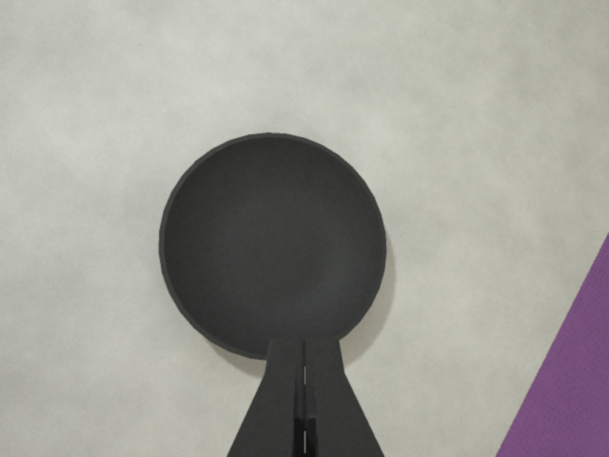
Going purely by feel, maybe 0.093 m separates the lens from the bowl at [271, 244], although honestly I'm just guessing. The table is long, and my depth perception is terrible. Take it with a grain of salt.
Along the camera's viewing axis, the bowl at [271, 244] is 0.277 m out.
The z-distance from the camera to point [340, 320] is 0.262 m.
